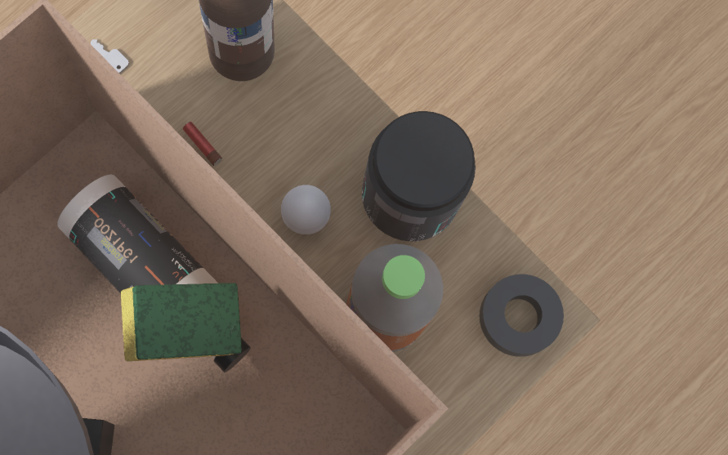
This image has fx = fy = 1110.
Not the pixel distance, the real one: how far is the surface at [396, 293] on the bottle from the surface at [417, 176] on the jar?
4.7 inches
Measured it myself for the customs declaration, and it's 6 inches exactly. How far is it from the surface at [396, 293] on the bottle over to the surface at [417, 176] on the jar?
6 inches
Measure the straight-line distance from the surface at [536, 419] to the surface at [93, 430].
56.4 inches
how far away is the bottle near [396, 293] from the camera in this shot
40.3 inches
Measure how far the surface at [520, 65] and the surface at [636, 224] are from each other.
17.4 inches
